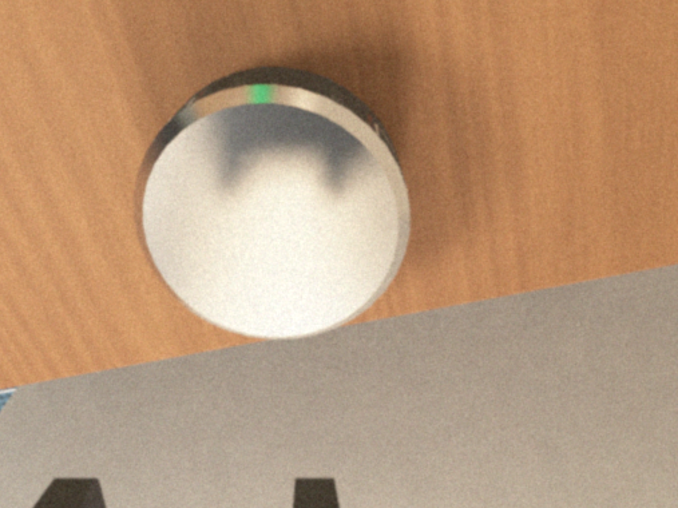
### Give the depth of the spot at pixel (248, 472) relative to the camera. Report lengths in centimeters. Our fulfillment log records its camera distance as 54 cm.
54 cm

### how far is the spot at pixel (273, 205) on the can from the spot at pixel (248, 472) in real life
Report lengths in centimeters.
About 41.5 cm

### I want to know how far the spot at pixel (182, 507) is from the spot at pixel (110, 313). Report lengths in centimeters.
About 34 cm

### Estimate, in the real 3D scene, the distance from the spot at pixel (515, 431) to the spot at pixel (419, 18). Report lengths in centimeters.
About 40.9 cm

